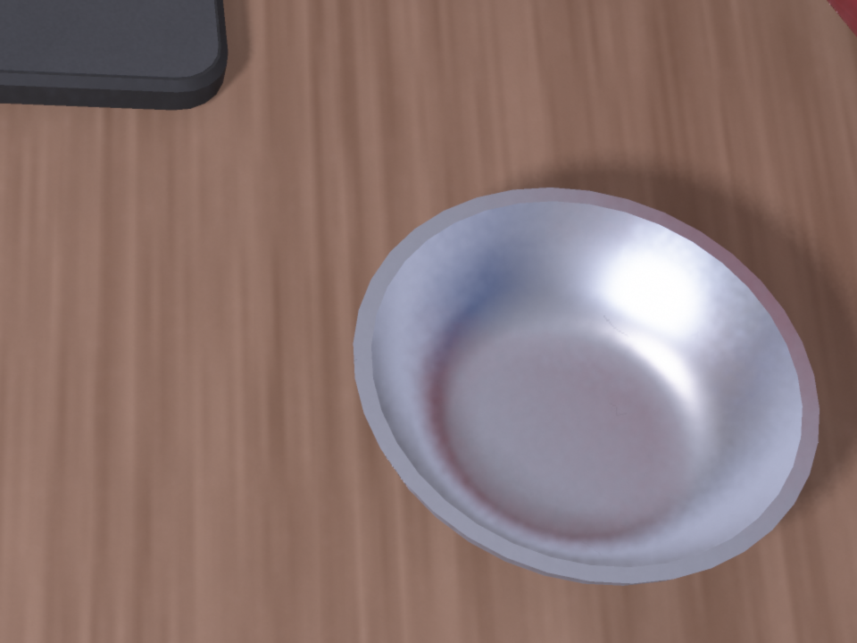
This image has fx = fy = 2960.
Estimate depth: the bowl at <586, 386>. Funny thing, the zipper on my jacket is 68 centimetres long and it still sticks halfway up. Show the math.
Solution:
Real size ≈ 7.9 cm
Opposite edges: (361, 305), (810, 468)
Size in the image = √((810 − 361)² + (468 − 305)²) = 478 px
Depth = focal length × real size / size in the image = 2960 × 7.9 / 478 = 48.9 cm
